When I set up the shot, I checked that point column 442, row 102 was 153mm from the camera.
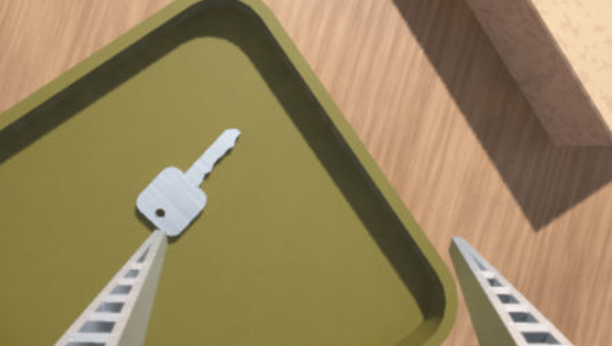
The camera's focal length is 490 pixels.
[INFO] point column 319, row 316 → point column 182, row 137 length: 67mm.
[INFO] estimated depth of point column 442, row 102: 153mm.
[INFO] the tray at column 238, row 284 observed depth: 145mm.
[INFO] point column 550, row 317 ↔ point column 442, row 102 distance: 76mm.
